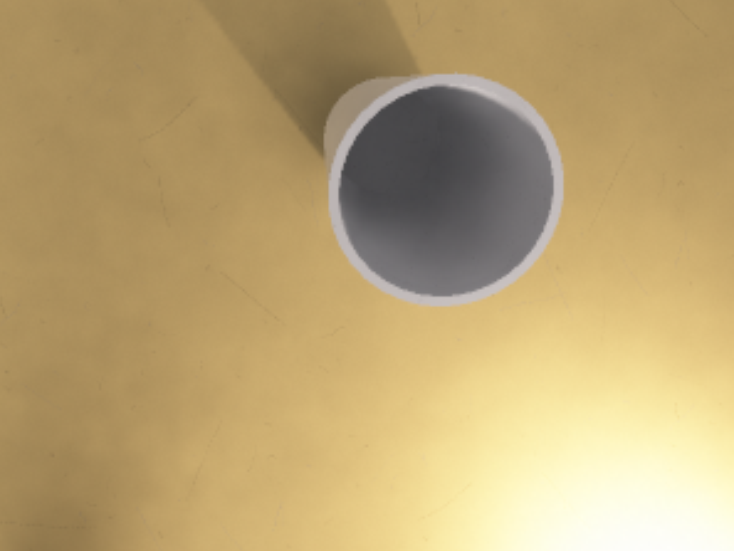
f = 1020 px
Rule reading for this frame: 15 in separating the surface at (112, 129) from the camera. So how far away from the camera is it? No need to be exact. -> 15 in
